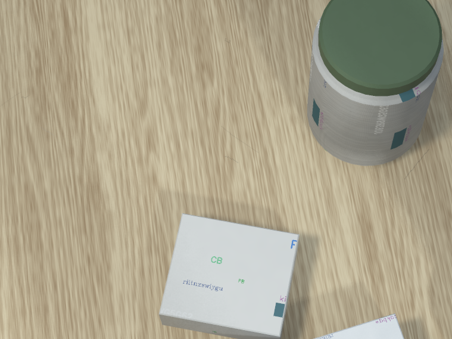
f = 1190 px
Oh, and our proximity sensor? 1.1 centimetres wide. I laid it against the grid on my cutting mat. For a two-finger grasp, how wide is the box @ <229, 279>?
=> I'd estimate 8.2 centimetres.
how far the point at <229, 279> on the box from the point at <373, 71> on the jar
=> Close to 17.1 centimetres.
